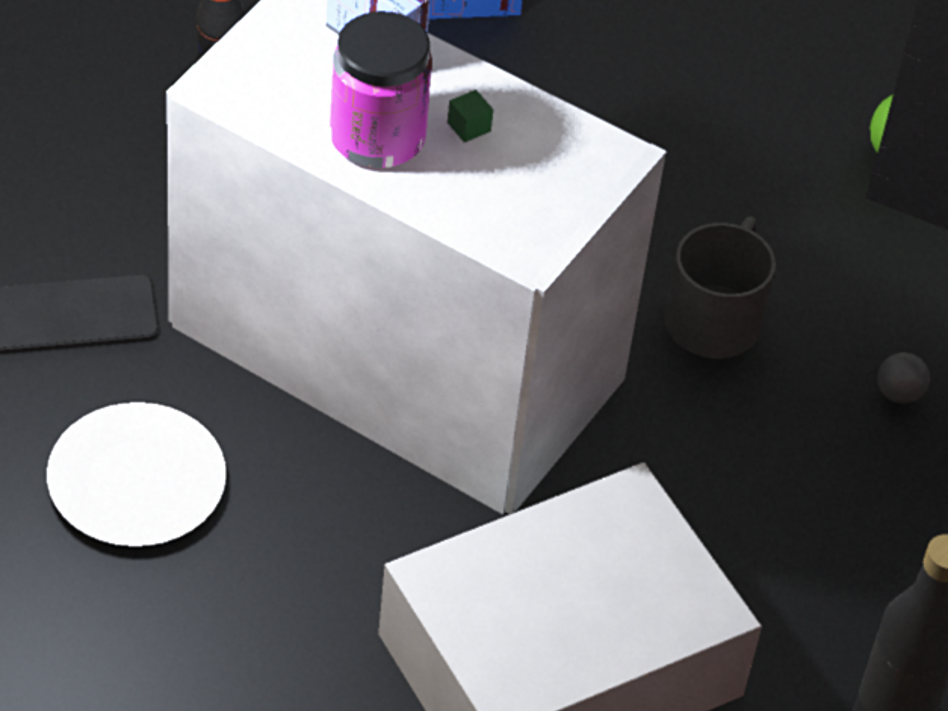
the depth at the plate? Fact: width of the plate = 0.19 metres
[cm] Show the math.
Physical span = 19.0 cm (from the question)
Endpoints: (47, 474), (224, 474)
Span in the image = 224 − 47 = 177 px
Focal length ≈ 2950 px
Depth = focal length × physical span / span in the image = 2950 × 19.0 / 177 = 316.7 cm
